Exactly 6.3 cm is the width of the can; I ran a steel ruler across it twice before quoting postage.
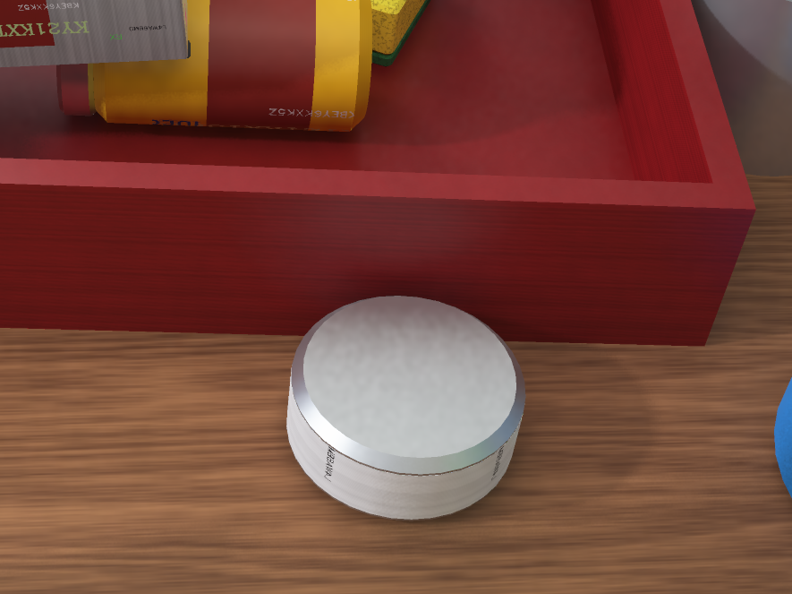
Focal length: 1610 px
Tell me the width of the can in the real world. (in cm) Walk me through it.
True span = 6.3 cm (your figure)
So the width is 6.3 cm.
